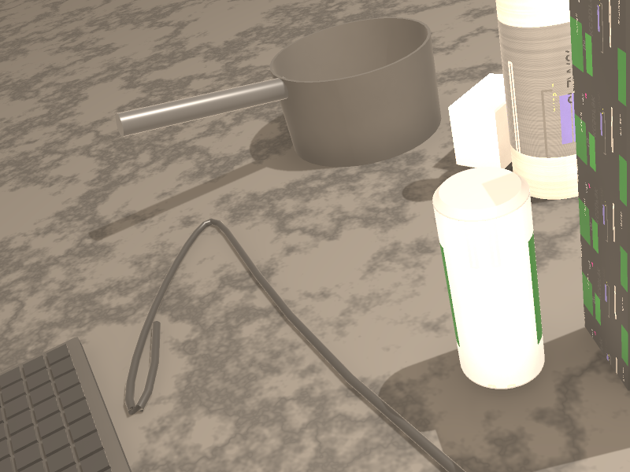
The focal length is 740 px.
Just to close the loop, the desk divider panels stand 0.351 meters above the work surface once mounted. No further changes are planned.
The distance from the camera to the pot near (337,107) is 0.718 meters.
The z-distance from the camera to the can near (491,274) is 0.409 meters.
